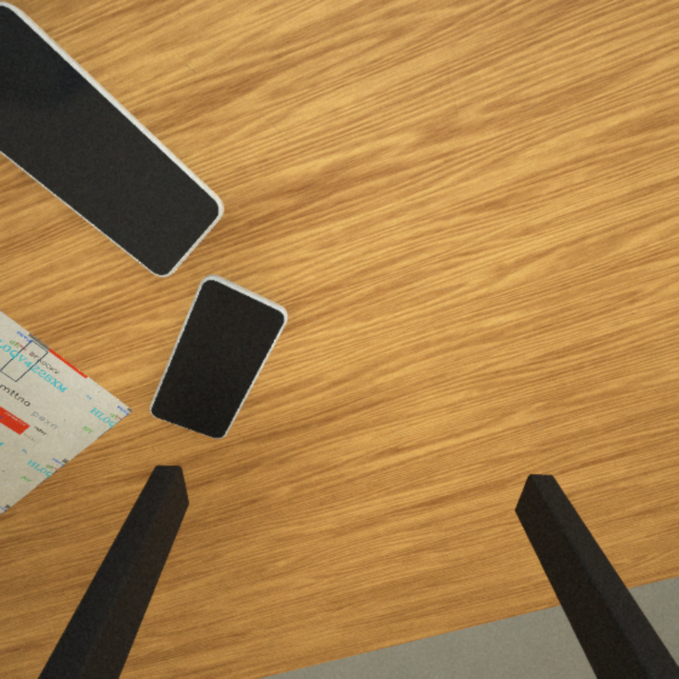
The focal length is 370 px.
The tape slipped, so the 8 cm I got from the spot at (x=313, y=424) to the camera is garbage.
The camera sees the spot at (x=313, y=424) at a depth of 34.6 cm.
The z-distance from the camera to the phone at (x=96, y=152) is 23.1 cm.
